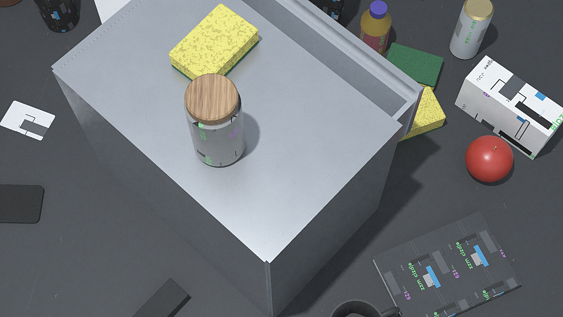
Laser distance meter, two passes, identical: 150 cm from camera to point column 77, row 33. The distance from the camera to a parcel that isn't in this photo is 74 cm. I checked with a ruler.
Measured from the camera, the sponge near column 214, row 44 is 108 cm away.
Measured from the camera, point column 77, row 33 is 150 cm away.
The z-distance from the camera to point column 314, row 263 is 123 cm.
